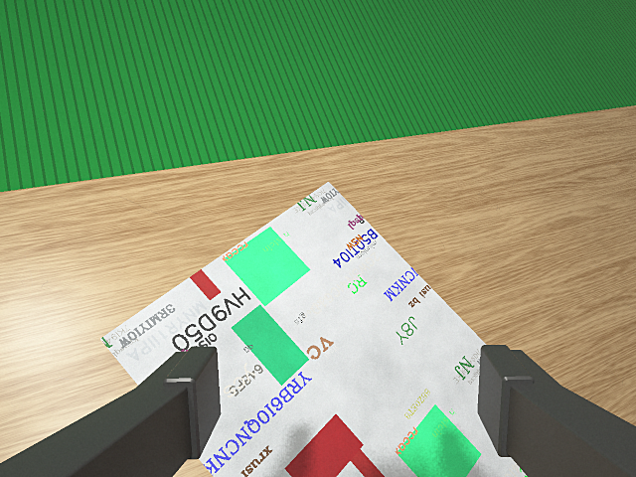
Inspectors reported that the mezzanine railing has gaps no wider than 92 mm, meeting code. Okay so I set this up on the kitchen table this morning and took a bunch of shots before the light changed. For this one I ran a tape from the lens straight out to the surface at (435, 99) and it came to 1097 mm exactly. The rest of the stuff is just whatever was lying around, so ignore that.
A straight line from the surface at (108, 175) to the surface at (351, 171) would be 630 mm long.
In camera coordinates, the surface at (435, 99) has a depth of 1097 mm.
